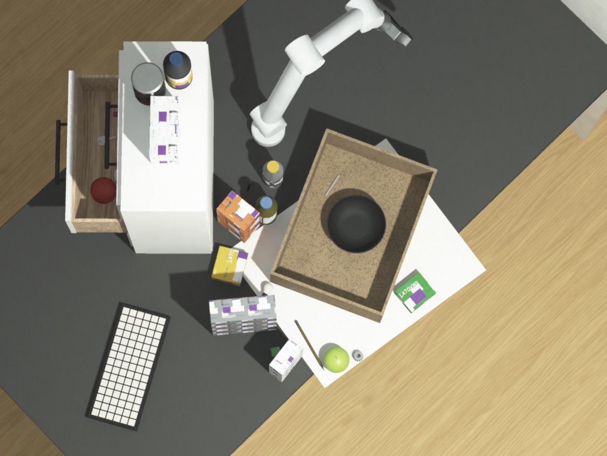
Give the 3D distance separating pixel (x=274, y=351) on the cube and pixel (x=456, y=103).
~0.81 metres

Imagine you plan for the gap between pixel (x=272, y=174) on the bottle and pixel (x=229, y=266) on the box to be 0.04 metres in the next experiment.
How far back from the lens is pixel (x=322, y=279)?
~4.71 metres

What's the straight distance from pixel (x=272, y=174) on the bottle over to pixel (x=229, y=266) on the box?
~0.26 metres

